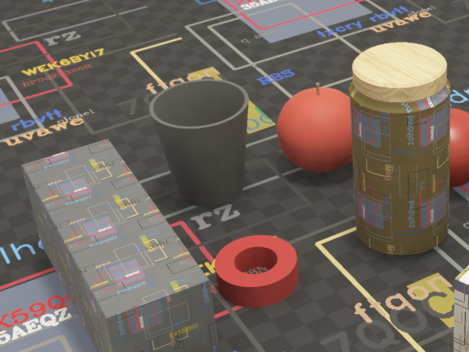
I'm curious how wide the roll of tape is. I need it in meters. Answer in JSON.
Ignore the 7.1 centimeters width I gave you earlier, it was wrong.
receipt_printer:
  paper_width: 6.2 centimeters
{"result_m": 0.058}
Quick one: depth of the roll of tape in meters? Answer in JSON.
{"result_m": 0.731}
